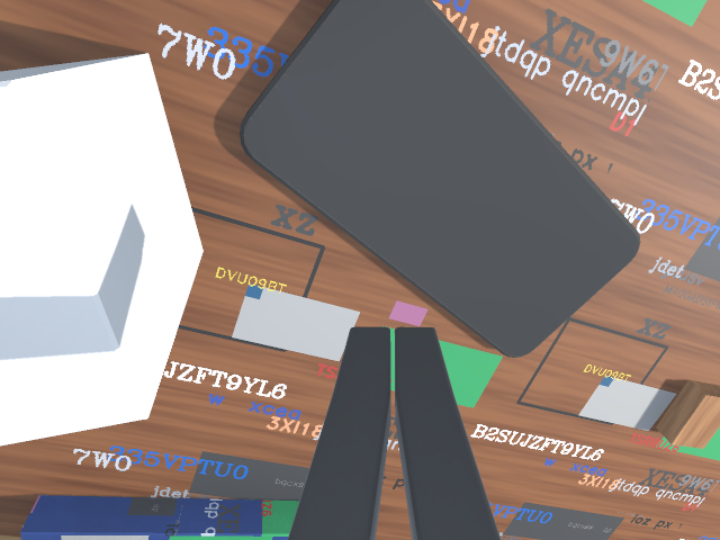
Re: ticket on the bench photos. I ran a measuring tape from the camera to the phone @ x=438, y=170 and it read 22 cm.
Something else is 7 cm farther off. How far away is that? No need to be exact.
29 cm.

